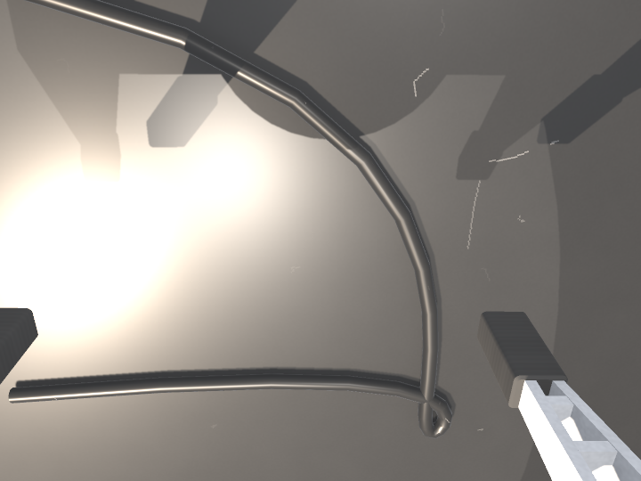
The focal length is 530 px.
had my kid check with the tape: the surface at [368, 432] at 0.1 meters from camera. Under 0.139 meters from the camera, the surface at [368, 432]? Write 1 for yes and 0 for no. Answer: 1
